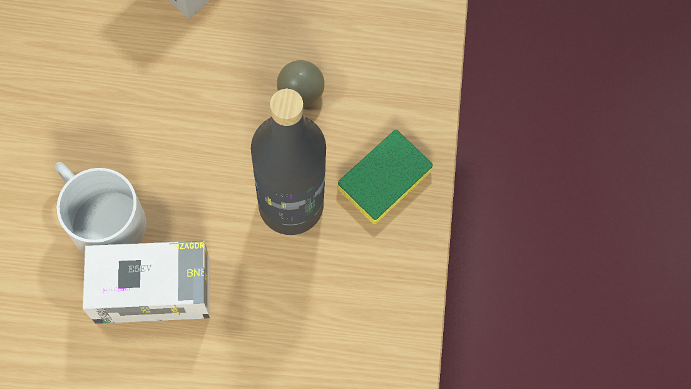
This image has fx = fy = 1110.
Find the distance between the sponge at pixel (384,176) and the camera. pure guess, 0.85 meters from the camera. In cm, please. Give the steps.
Physical span: about 10.1 cm
Opposite edges: (354, 205), (415, 147)
Span in the image = sqrt((415 - 354)^2 + (205 - 147)^2) = 84 px
Distance from the camera = focal length * physical span / span in the image = 1110 * 10.1 / 84 = 133.5 cm
